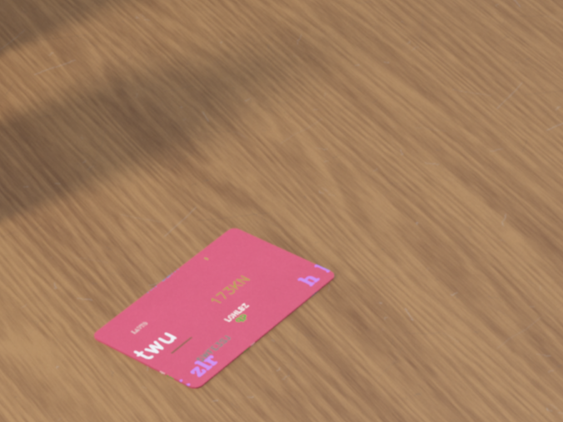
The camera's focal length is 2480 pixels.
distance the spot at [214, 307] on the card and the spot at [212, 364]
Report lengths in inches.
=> About 1.4 inches.
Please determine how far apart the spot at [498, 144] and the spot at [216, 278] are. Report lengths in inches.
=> About 5.7 inches.
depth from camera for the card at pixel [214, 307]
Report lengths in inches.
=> About 38.2 inches.
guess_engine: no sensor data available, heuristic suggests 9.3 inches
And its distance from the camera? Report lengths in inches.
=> About 38.2 inches.
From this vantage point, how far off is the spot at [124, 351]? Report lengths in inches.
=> About 37.4 inches.
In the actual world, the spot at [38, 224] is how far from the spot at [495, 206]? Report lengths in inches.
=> About 7.4 inches.
